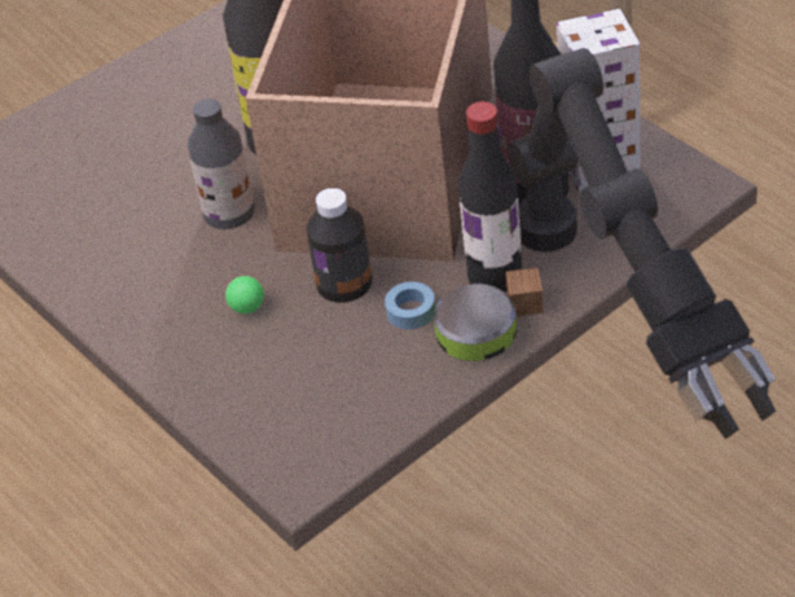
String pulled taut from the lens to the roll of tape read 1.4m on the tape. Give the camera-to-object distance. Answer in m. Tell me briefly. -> Seen from the camera, the roll of tape lies at a depth of 1.4m.
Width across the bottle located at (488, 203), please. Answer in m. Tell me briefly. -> Width-wise, the bottle located at (488, 203) comes in at 0.04m.
